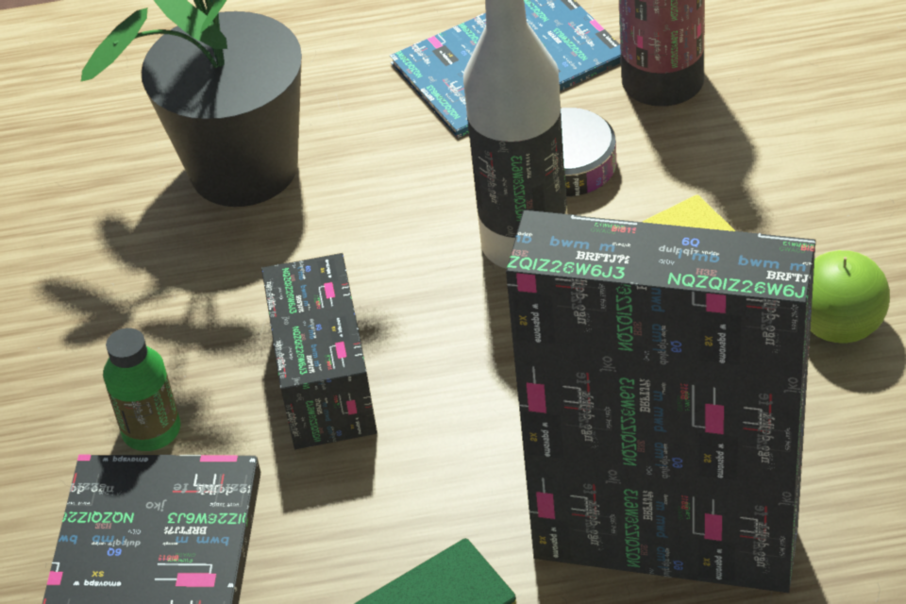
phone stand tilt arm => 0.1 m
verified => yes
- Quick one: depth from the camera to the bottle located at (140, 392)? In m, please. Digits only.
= 1.62
